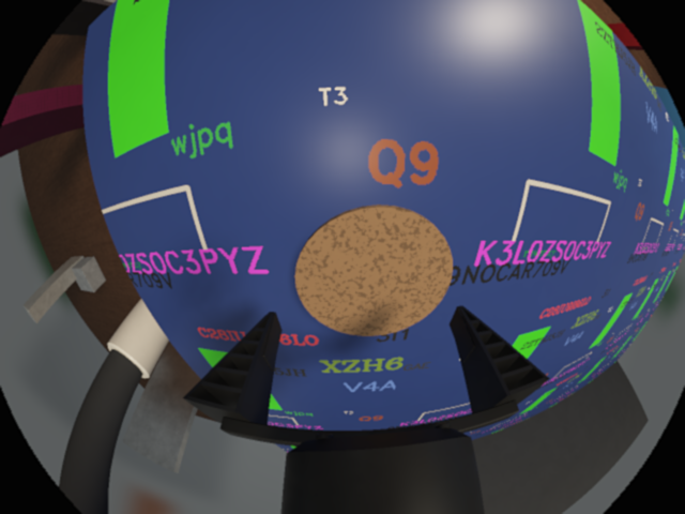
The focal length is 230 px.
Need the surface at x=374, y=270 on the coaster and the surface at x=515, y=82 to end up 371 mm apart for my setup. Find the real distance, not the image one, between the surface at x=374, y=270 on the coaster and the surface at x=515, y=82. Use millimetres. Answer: Straight line: 146 mm.
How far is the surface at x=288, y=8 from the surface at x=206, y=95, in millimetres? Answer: Just about 63 mm.
